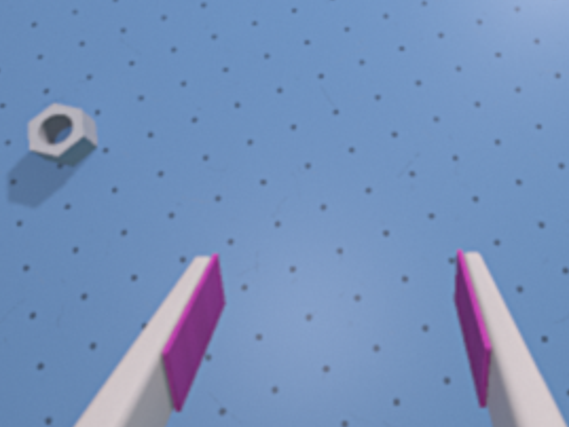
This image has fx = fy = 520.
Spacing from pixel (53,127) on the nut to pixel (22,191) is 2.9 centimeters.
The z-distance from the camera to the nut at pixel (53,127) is 23.8 centimeters.
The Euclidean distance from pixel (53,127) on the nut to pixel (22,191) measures 2.9 centimeters.
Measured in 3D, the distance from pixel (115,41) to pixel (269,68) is 7.5 centimeters.
